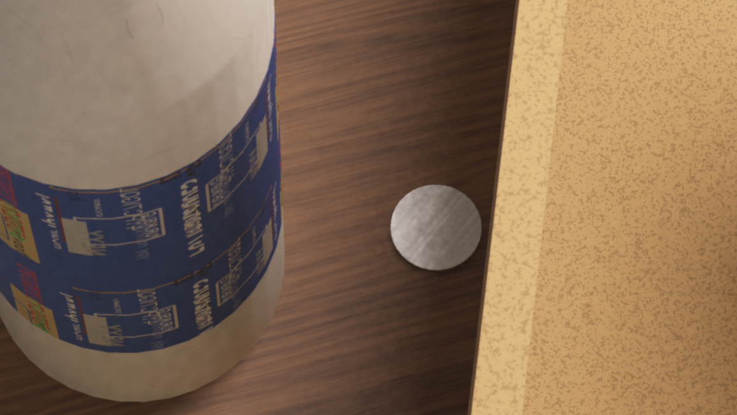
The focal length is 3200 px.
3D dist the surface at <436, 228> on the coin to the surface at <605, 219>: 1.7 inches
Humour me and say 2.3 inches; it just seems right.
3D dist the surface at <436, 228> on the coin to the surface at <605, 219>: 1.7 inches
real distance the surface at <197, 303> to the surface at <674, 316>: 5.3 inches
